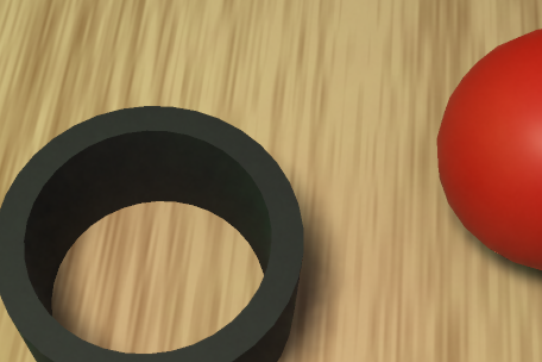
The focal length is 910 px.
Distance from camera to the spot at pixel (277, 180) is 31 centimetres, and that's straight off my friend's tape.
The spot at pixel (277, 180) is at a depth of 31 centimetres.
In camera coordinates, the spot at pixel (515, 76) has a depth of 30.8 centimetres.
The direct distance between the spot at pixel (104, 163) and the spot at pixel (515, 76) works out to 14.5 centimetres.
